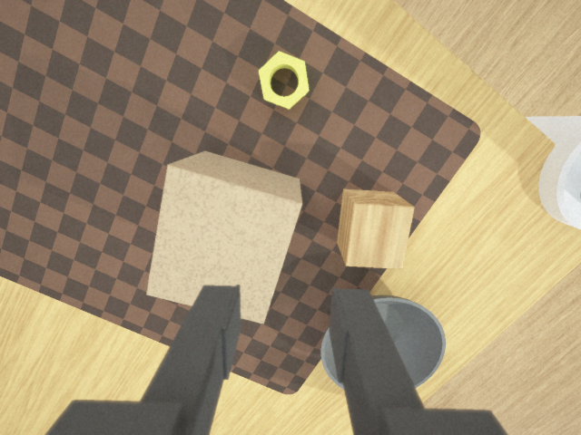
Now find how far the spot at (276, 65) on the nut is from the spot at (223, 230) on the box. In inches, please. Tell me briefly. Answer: About 4.7 inches.
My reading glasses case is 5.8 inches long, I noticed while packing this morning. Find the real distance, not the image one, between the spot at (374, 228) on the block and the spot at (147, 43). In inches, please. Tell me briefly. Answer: I get 8.3 inches.
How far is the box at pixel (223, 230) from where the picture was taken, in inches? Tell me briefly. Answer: Depth: 6.9 inches.
